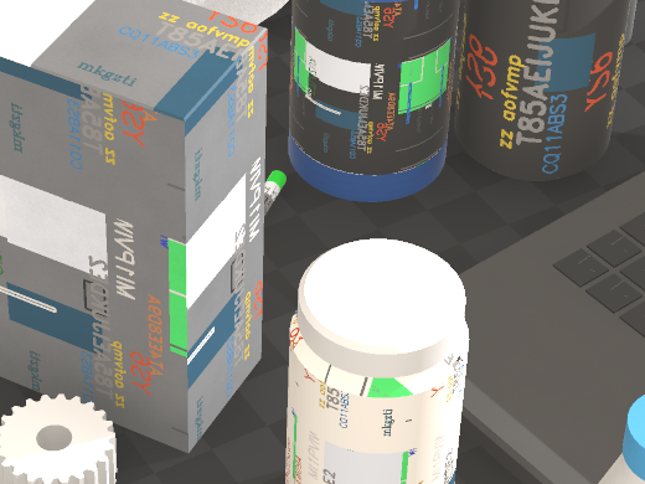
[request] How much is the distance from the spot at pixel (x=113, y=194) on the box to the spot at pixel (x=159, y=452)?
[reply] 120 mm
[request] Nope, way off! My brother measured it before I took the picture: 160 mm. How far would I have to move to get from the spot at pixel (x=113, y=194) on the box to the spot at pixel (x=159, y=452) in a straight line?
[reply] 160 mm
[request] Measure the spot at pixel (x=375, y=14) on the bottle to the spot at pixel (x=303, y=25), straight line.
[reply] 51 mm
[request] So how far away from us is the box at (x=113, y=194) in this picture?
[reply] 1077 mm
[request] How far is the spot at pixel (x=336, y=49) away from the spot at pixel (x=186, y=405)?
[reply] 225 mm
